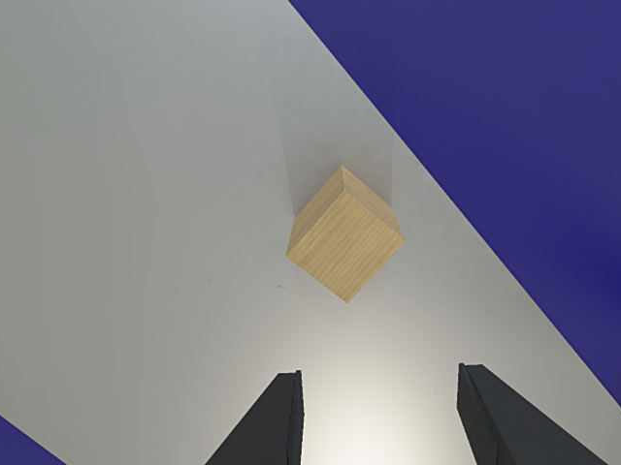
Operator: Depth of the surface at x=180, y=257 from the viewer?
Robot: ~314 millimetres
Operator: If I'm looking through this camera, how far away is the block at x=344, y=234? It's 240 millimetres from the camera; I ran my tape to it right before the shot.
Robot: 240 millimetres
